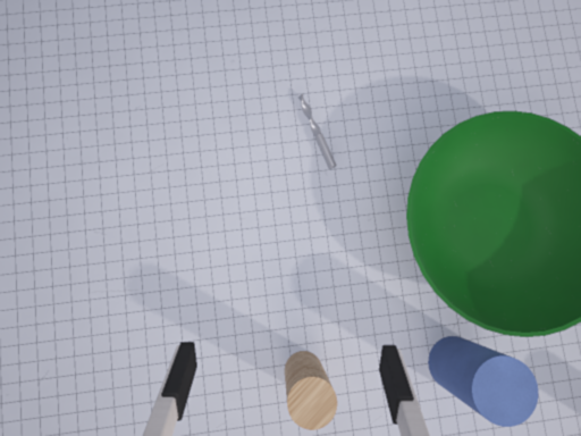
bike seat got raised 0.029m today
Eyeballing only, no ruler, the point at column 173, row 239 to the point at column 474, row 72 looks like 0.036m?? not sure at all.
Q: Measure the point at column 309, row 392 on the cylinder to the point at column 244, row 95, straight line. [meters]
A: 0.219
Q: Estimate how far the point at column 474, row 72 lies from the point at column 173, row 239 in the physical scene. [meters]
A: 0.277
